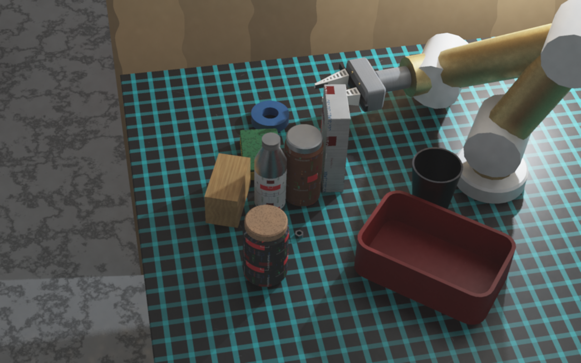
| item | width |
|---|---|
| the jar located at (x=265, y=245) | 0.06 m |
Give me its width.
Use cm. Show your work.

True size = 6.0 cm (from the question)
No estimate is needed, so the answer is 6.0 cm.
